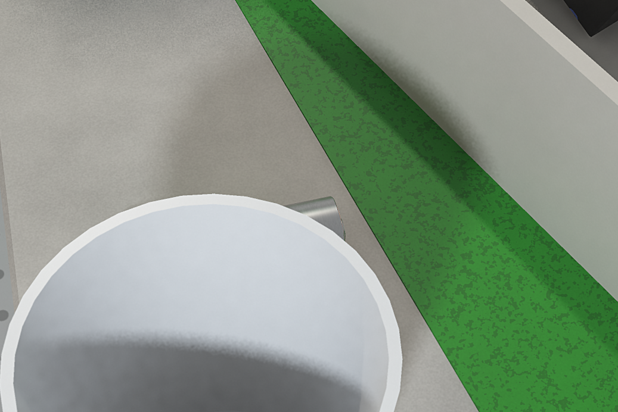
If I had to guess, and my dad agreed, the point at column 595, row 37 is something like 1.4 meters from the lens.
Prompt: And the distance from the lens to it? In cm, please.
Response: 47.6 centimeters.

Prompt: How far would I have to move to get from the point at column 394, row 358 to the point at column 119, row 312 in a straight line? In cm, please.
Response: 7.8 centimeters.

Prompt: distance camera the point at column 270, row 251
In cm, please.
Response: 34.5 centimeters.

